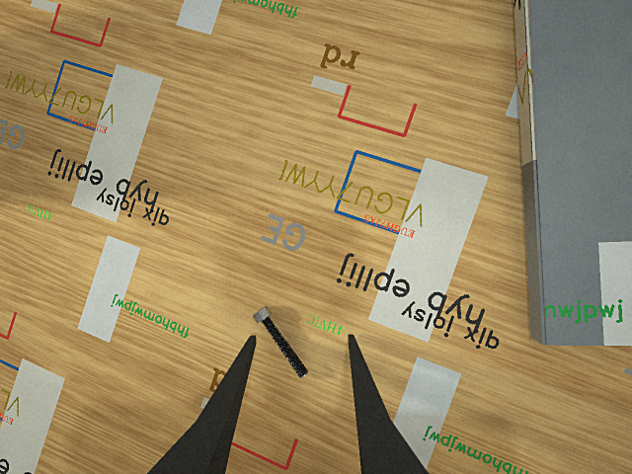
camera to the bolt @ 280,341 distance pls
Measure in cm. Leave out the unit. 14.6
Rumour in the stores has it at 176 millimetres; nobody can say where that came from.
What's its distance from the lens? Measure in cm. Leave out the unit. 14.6
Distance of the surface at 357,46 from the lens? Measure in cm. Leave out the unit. 14.9
